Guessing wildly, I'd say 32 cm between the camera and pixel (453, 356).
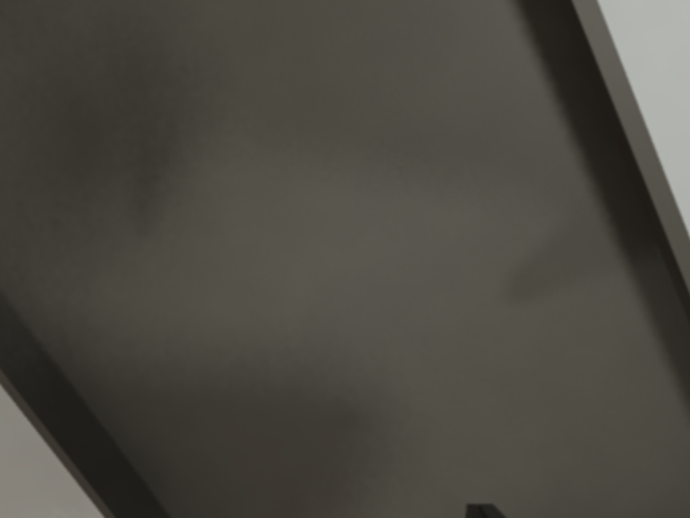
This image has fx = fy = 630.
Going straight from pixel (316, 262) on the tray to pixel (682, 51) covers 10.3 cm.
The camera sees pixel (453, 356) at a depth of 18.8 cm.
